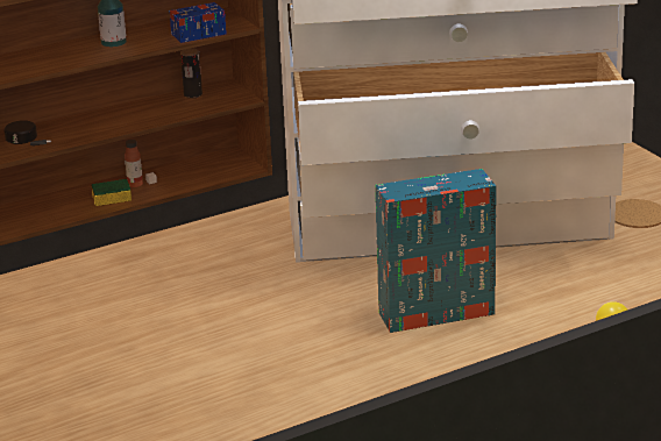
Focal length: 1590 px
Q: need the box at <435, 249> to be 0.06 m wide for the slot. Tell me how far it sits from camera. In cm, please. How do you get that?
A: Actual size ≈ 17.5 cm
Endpoints: (378, 252), (495, 249)
Apparent size = sqrt((495 - 378)^2 + (252 - 249)^2) = 117 px
Depth = focal length * actual size / apparent size = 1590 * 17.5 / 117 = 237.8 cm
